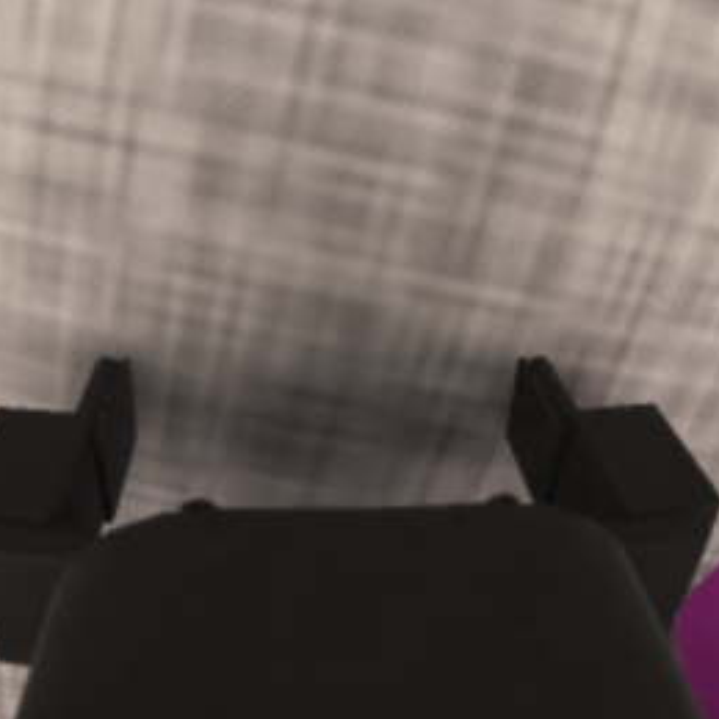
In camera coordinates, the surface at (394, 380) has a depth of 5.7 inches.
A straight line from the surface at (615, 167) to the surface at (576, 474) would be 2.1 inches long.
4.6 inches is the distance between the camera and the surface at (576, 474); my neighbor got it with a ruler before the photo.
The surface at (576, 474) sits 4.6 inches from the camera.
